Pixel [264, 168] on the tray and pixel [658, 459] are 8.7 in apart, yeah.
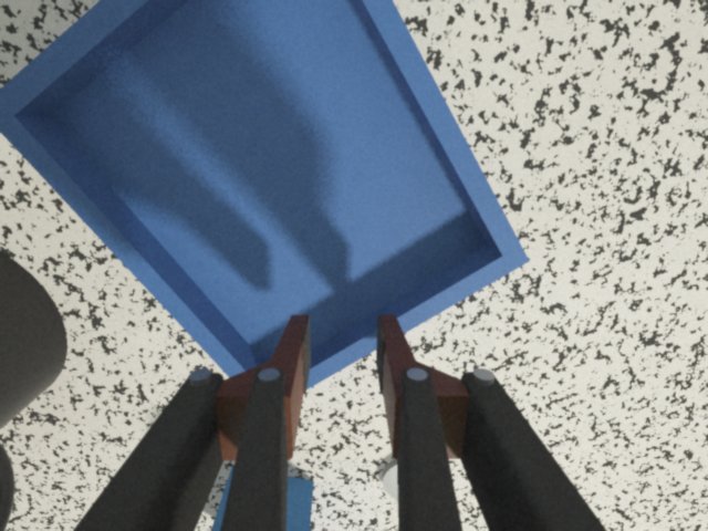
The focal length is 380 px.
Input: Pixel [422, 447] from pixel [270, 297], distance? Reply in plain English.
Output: Taking depth into account, pixel [422, 447] and pixel [270, 297] are 3.5 in apart.
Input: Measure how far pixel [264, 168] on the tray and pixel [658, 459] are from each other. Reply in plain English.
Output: The vector from pixel [264, 168] on the tray to pixel [658, 459] has a length of 8.7 in.
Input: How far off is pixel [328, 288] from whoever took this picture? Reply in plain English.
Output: The distance between the lens and pixel [328, 288] is 5.6 in.
